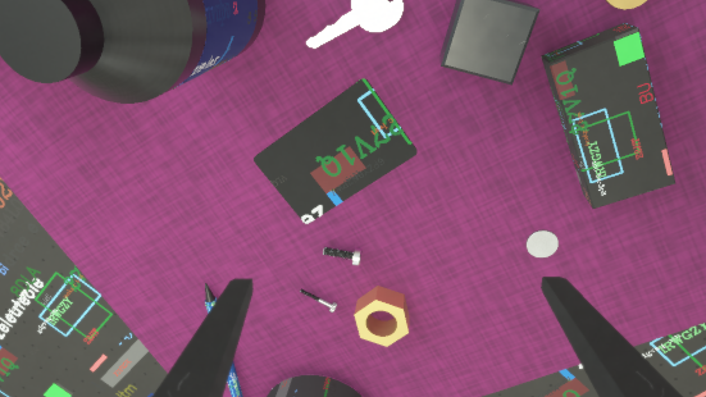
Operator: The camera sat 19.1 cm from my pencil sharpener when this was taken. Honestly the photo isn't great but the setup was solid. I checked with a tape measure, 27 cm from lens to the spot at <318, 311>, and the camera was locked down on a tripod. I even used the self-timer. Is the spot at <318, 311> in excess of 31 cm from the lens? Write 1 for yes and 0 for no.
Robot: 0
